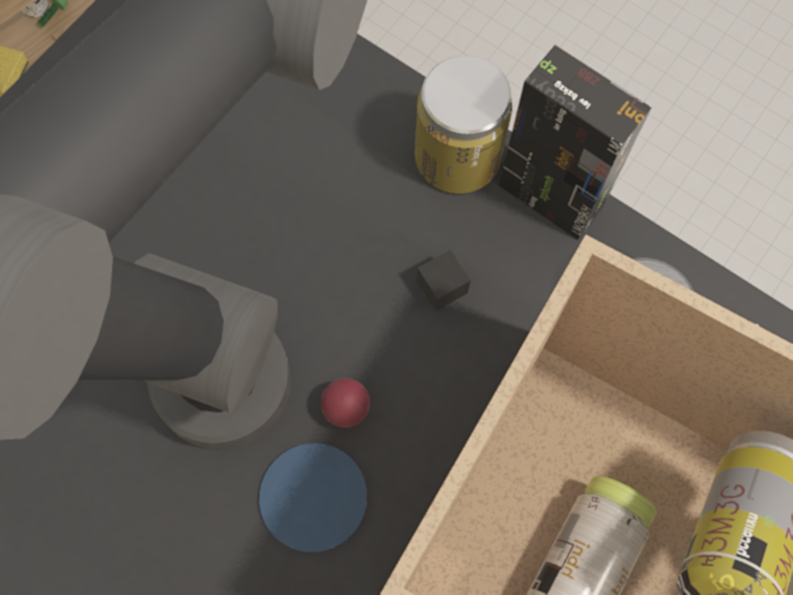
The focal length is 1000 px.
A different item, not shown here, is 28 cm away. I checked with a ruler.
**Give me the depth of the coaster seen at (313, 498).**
approximately 81 cm

